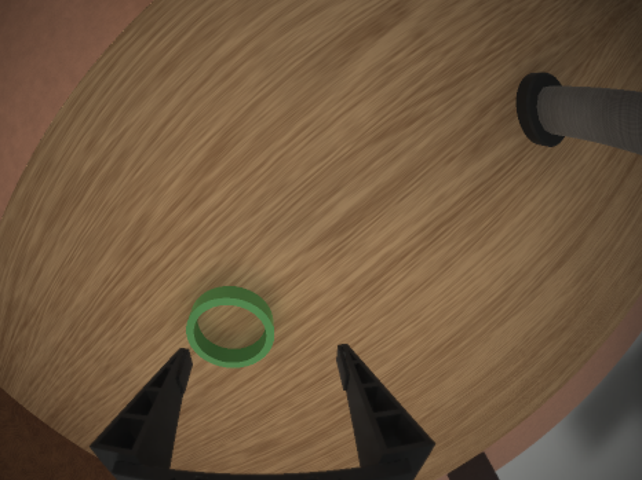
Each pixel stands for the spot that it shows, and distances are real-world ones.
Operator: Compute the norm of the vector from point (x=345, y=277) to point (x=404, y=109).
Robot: Approx. 18 centimeters
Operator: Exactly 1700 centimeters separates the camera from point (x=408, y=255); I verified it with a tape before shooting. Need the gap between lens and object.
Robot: That 1700 centimeters doesn't fit this picture. I'd estimate 32.7 centimeters.
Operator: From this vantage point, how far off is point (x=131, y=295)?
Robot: Approx. 28.6 centimeters
